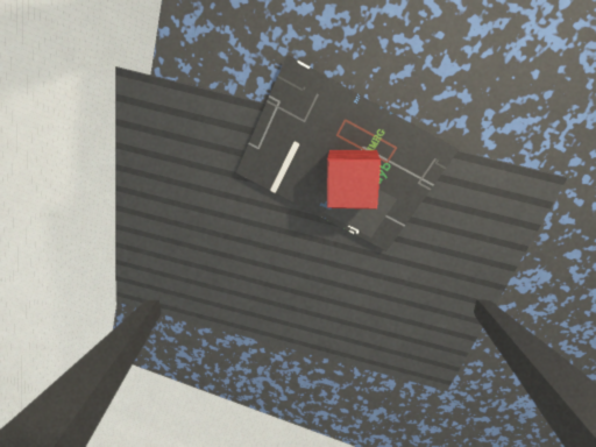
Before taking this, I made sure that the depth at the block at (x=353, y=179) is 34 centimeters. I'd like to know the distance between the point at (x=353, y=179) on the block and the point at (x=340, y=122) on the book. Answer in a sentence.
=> I get 7 centimeters.
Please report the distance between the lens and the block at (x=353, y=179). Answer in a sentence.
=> The camera is 34 centimeters from the block at (x=353, y=179).
